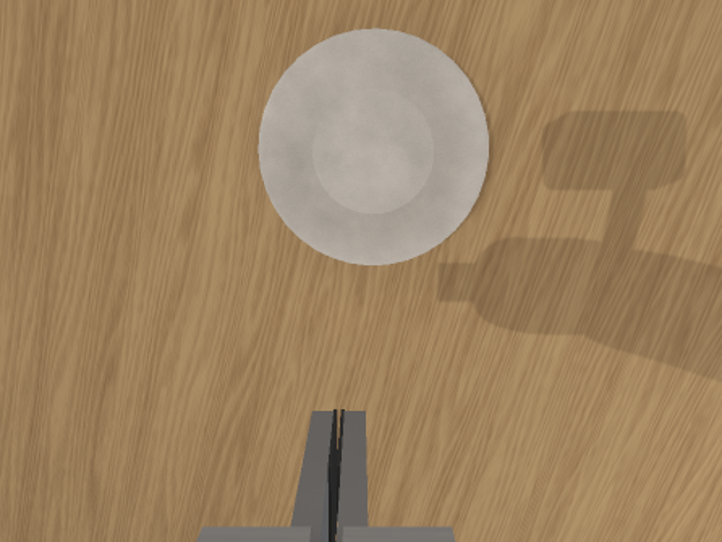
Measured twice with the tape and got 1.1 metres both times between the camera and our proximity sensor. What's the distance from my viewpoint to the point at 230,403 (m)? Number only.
0.369
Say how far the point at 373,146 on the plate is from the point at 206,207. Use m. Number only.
0.119
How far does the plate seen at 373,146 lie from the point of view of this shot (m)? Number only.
0.317
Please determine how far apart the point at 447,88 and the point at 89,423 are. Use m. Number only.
0.352
